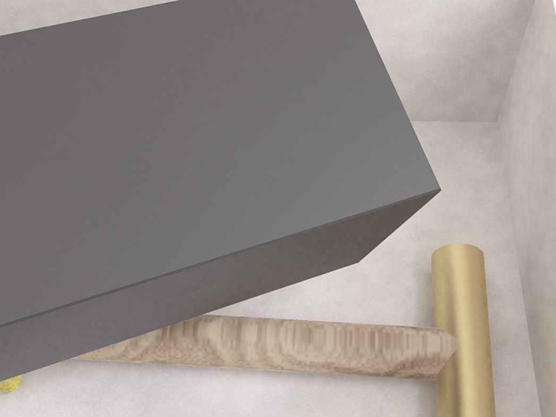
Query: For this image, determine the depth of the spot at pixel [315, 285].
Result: I'd say 18.6 inches.
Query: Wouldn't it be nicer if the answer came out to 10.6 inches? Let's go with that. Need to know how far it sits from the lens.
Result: That's 18.6 inches.
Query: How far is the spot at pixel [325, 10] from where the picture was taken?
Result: Depth: 13.9 inches.
